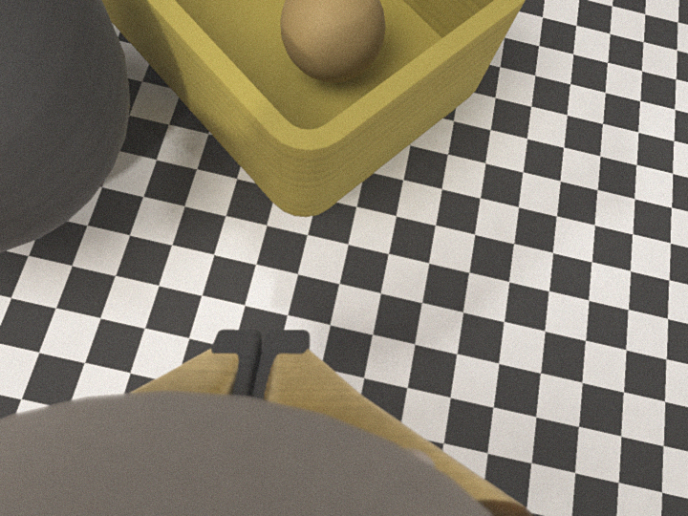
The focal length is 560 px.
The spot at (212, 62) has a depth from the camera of 10.7cm.
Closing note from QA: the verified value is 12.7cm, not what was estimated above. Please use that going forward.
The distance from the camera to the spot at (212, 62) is 12.7cm.
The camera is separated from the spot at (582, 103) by 18.3cm.
